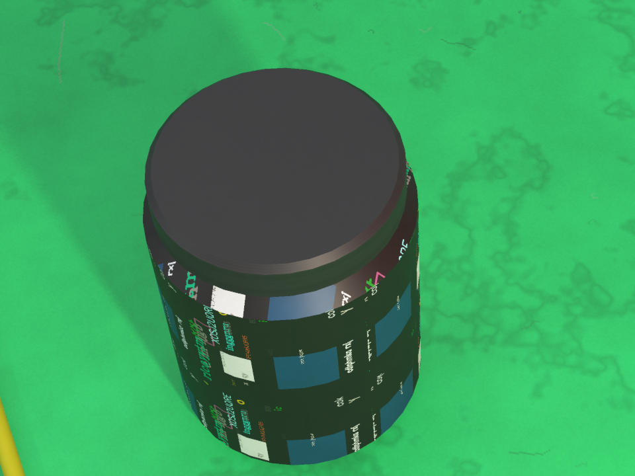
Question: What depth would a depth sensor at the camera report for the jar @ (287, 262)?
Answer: 43.1 cm.

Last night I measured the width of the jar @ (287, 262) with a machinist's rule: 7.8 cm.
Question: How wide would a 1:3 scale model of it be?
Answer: 2.6 cm.

